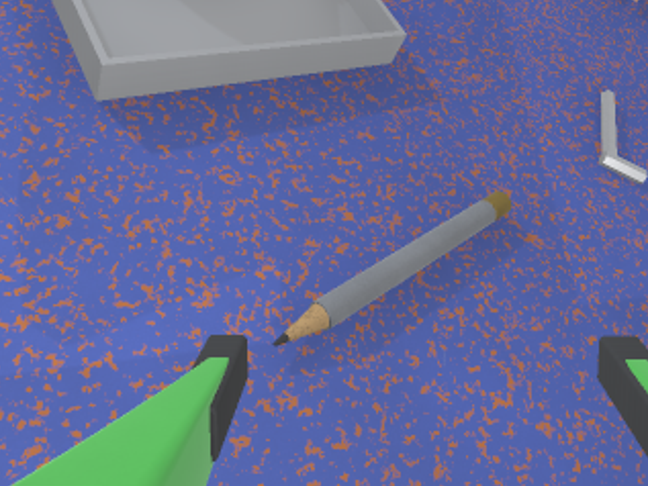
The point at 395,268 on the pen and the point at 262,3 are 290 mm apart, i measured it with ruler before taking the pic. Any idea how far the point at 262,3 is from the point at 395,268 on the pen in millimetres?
290 mm
